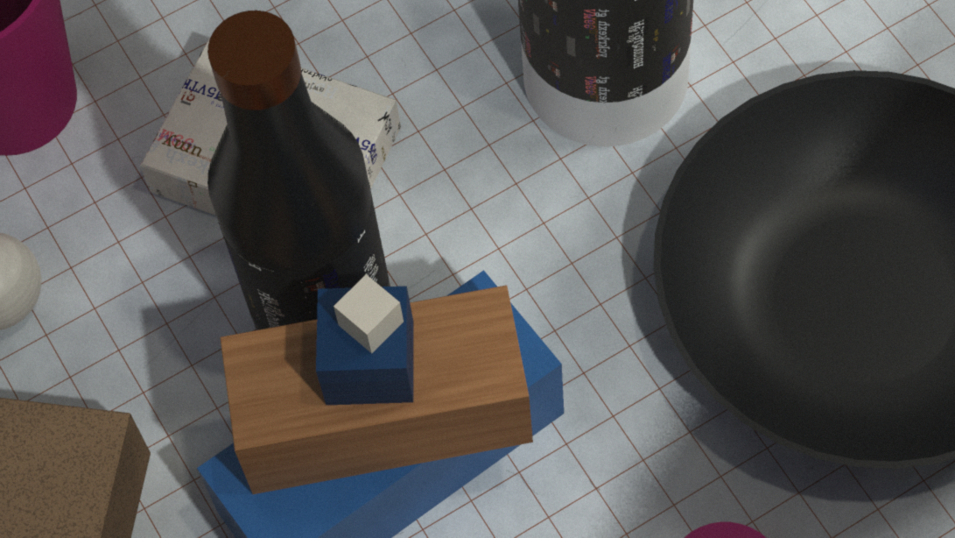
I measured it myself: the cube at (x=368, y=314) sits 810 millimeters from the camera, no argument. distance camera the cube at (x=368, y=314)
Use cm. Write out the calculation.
Depth = 81.0 cm (your figure)
Answer: 81.0 cm
